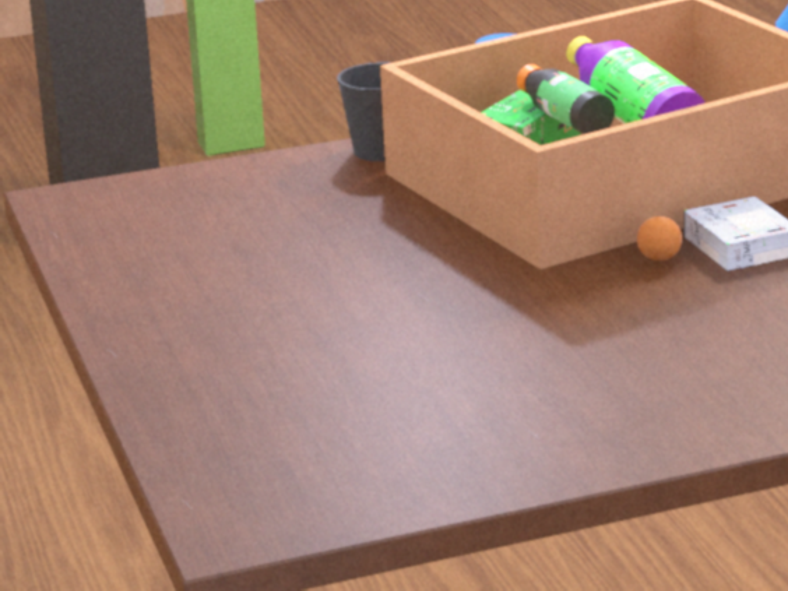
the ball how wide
For the ball, the width is 0.04m.
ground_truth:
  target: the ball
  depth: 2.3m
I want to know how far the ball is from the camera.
The ball has a depth from the camera of 2.3m.
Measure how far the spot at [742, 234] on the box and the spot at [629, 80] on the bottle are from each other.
The Euclidean distance from the spot at [742, 234] on the box to the spot at [629, 80] on the bottle measures 0.21m.
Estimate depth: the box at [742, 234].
Along the camera's viewing axis, the box at [742, 234] is 2.31m out.
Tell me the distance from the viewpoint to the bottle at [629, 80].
The depth at the bottle at [629, 80] is 2.41m.
